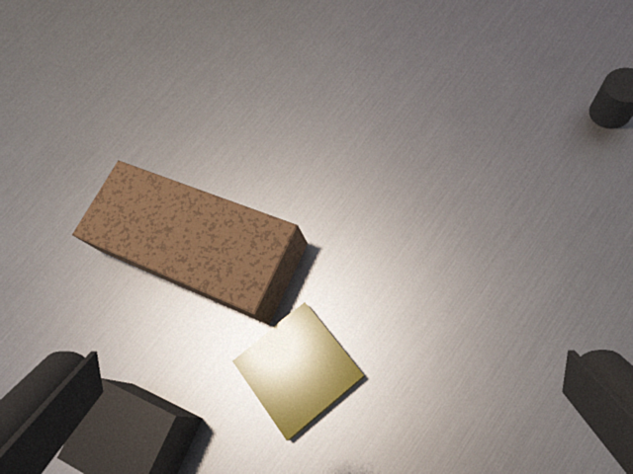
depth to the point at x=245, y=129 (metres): 0.31
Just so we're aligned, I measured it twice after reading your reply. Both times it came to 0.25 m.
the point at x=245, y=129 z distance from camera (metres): 0.25
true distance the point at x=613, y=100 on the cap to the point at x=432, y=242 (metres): 0.09
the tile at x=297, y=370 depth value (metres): 0.2
